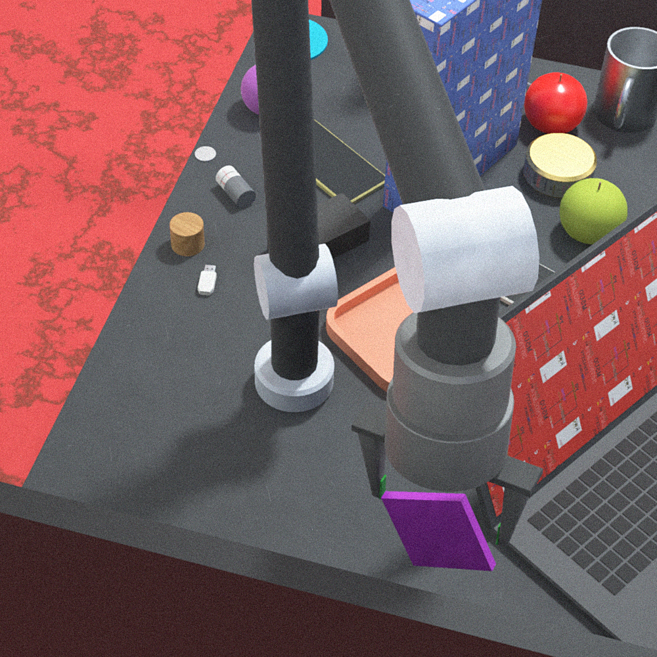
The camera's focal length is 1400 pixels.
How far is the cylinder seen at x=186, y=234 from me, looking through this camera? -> I'd say 157.3 centimeters.
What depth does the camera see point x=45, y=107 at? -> Around 290.1 centimeters.
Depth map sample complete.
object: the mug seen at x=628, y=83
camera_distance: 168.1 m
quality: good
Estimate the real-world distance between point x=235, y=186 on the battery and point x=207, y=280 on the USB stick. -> About 13.9 centimeters.
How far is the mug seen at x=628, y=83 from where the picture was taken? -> Roughly 168.1 centimeters. The 168.1 m figure must have the wrong number or unit.
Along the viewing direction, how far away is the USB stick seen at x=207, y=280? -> The depth is 156.1 centimeters.
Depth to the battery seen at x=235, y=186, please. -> That's 163.8 centimeters.
